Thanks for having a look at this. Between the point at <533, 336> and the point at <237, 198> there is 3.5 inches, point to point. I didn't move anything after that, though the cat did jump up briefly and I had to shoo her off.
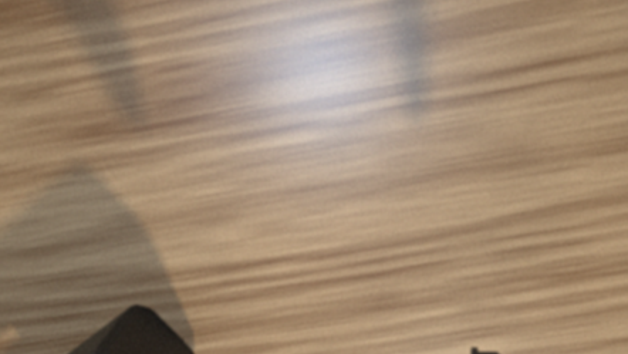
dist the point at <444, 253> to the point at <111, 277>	3.6 inches
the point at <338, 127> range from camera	5.6 inches
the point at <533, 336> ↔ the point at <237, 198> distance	3.5 inches
